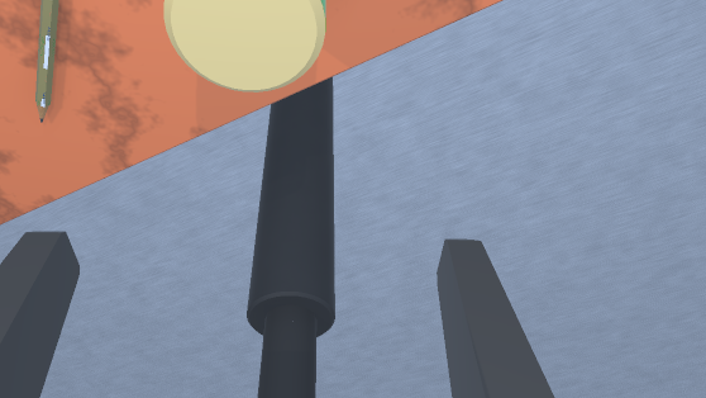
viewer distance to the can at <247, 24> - 0.266 m
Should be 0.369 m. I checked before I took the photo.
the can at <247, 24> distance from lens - 0.369 m
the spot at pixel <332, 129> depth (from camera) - 1.101 m
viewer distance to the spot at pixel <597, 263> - 2.368 m
